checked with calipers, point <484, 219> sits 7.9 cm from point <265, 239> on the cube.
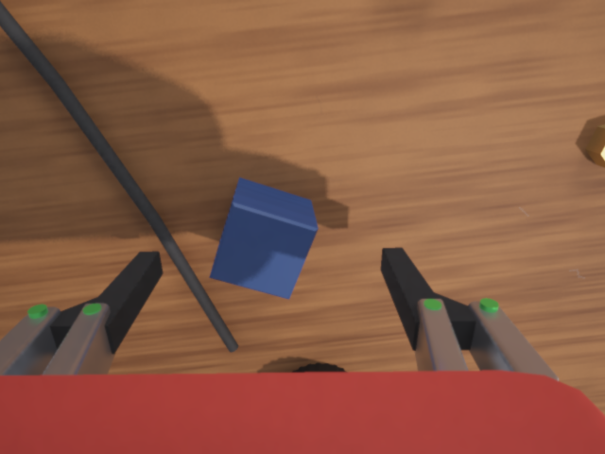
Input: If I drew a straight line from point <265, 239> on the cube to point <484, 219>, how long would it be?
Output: The answer is 7.9 cm.
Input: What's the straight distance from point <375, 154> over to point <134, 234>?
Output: I get 8.4 cm.
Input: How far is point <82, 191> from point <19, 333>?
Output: I get 5.7 cm.
